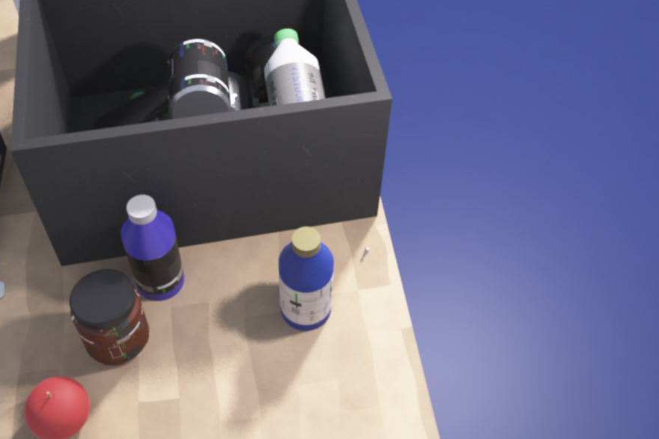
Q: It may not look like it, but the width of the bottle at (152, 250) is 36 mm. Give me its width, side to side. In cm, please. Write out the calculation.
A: Physical span = 3.6 cm (your figure)
So the width is 3.6 cm.
